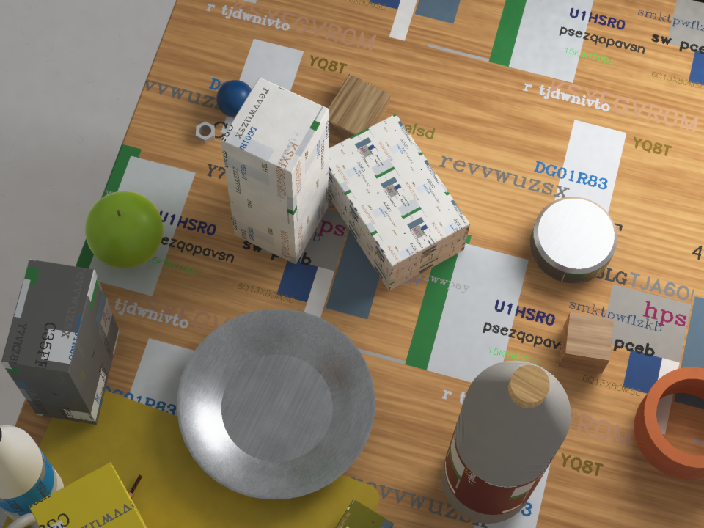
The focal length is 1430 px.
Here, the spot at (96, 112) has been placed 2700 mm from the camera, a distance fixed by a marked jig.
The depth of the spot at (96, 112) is 2700 mm.
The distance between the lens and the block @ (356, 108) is 1693 mm.
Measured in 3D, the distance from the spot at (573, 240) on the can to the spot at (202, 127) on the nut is 459 mm.
